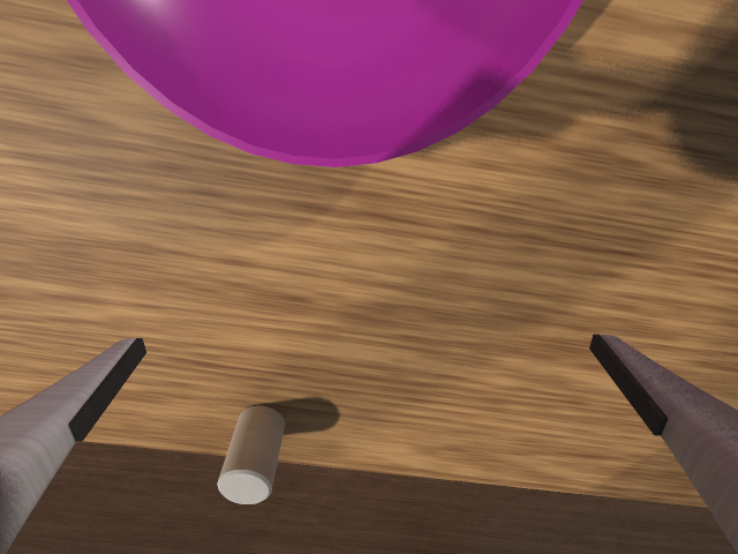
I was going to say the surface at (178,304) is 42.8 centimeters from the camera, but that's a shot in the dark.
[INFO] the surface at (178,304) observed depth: 22.2 centimeters
